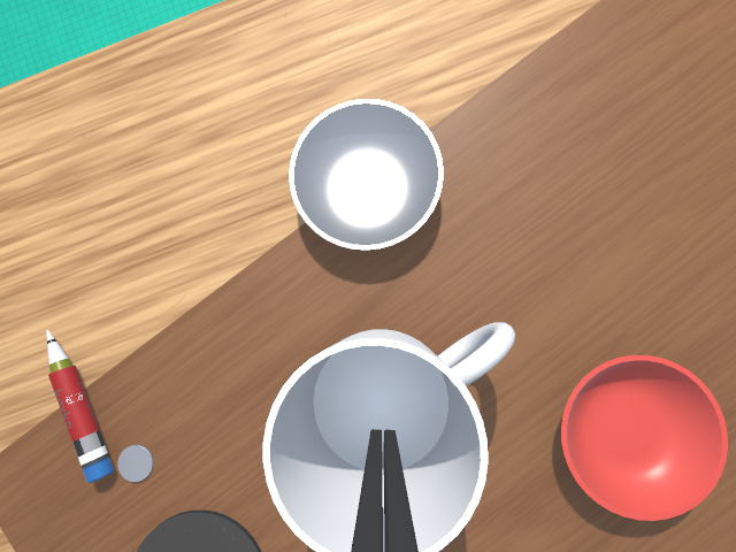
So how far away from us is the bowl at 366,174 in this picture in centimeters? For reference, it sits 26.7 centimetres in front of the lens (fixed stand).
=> 26.7 centimetres.
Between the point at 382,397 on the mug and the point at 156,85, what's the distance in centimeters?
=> 23.7 centimetres.
